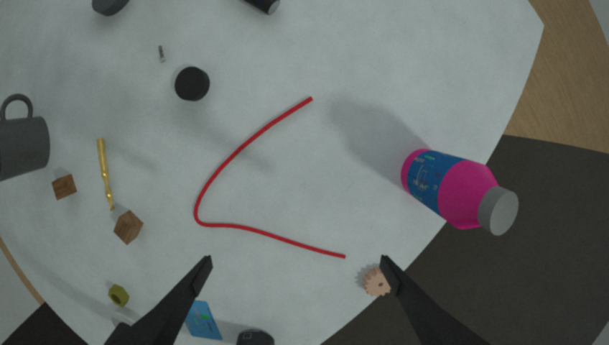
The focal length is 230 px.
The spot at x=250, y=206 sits 0.23m from the camera.
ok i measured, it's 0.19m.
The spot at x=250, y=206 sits 0.19m from the camera.
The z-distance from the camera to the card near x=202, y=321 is 0.22m.
